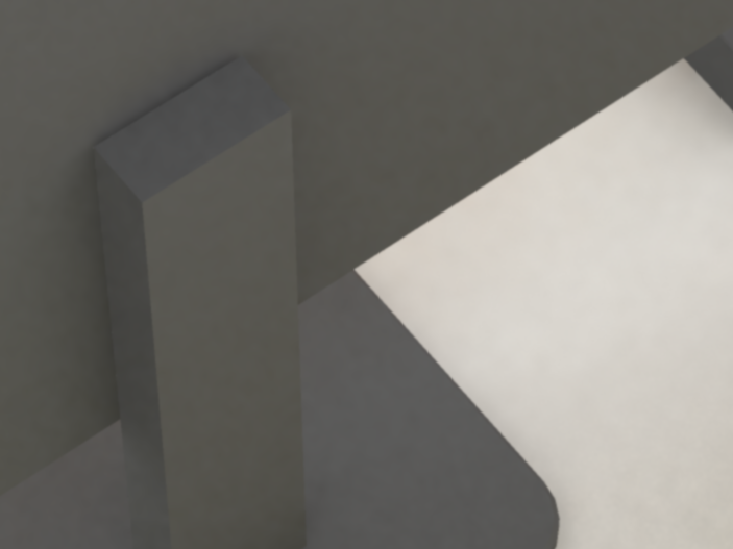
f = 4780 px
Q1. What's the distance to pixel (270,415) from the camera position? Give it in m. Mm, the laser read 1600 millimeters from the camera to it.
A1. It's 1.6 m, as stated.

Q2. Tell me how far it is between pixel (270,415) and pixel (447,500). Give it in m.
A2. Straight line: 0.12 m.

